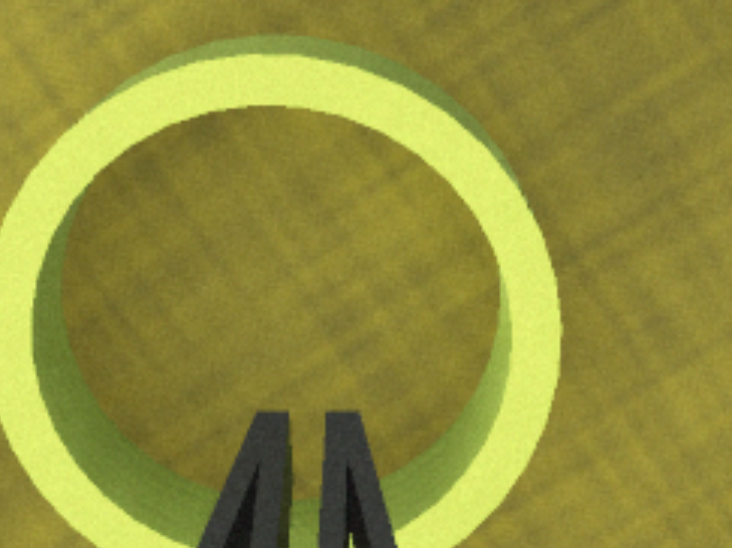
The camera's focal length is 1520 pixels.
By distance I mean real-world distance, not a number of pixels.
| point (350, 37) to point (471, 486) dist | 3 inches |
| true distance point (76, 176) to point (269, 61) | 1.4 inches |
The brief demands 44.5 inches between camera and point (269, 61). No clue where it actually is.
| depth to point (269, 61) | 9 inches |
